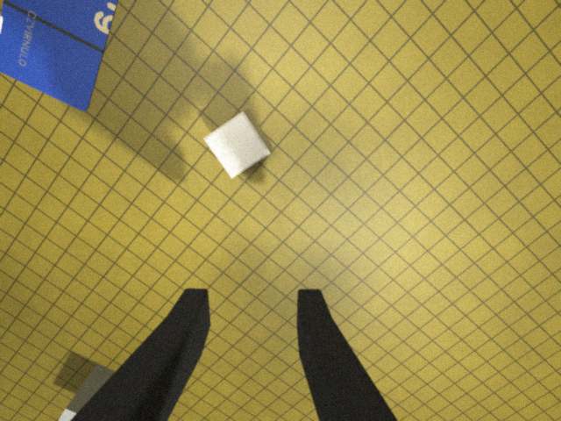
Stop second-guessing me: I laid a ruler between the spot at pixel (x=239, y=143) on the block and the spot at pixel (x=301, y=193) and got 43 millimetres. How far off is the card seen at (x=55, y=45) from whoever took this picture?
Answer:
~141 millimetres
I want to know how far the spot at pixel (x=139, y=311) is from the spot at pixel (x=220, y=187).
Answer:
~91 millimetres
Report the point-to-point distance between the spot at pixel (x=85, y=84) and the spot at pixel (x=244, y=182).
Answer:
~83 millimetres
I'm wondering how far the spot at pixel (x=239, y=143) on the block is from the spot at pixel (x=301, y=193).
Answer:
43 millimetres
